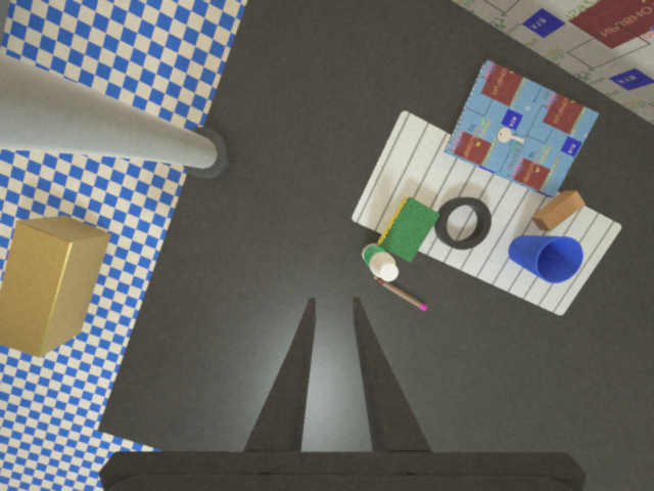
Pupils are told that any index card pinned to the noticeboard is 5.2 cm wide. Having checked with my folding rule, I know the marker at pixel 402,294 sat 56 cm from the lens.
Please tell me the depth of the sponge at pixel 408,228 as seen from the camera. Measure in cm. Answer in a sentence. The scene depth at the sponge at pixel 408,228 is 50.8 cm.
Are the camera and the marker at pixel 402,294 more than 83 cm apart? No
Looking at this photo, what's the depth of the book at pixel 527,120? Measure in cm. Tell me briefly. The book at pixel 527,120 sits 49.4 cm from the camera.
